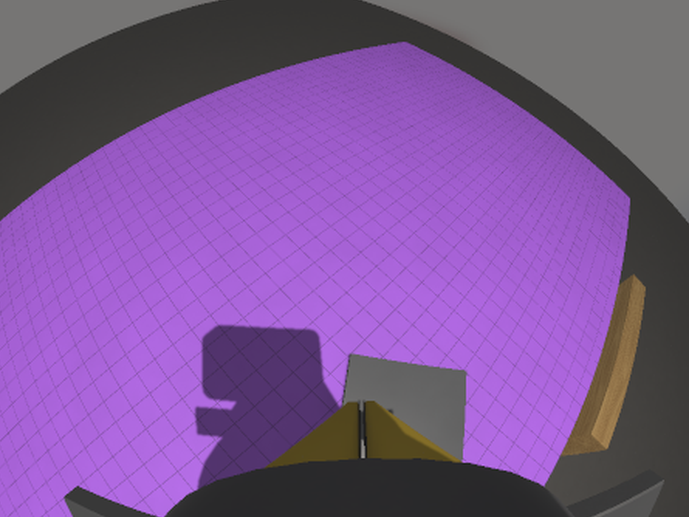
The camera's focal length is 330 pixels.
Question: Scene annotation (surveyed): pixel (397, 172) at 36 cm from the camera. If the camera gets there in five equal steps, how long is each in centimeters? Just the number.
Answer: 7.2

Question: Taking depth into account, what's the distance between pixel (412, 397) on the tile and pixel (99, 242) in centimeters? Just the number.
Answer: 31.5

